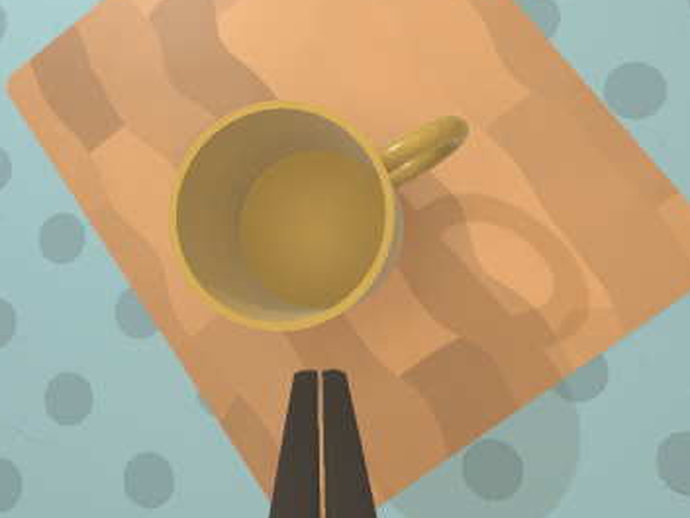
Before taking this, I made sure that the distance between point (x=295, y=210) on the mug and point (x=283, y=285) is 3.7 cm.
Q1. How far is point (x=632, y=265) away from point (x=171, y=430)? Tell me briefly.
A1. I get 23.4 cm.

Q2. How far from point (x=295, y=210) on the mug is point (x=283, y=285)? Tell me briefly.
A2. I get 3.7 cm.

